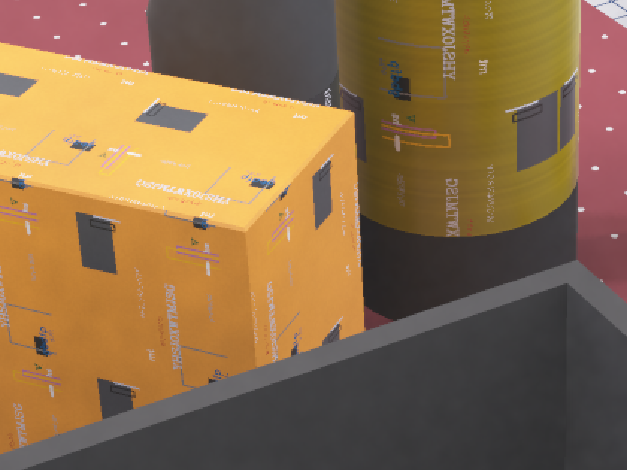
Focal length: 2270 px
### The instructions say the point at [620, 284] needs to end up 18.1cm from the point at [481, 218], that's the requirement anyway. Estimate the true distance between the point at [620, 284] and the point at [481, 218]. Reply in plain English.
About 7.4cm.

